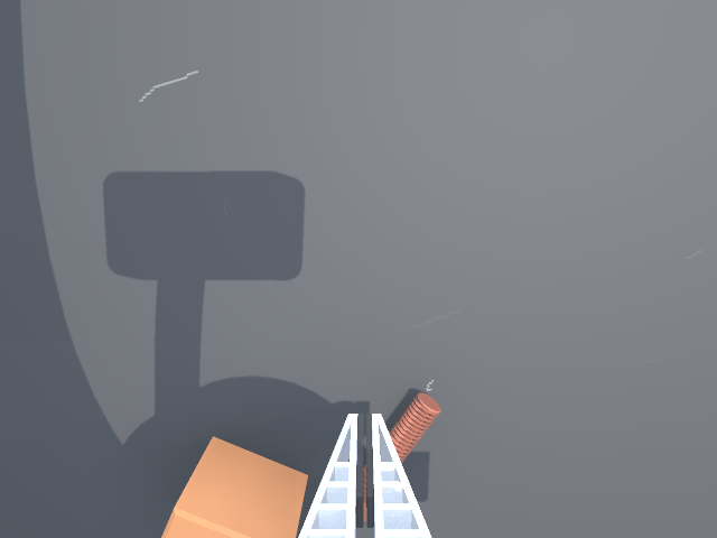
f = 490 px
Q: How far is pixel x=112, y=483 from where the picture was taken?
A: 7.5 in
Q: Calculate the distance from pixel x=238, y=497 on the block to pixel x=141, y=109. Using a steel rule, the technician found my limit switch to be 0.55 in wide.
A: 5.1 in
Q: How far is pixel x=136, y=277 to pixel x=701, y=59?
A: 7.5 in
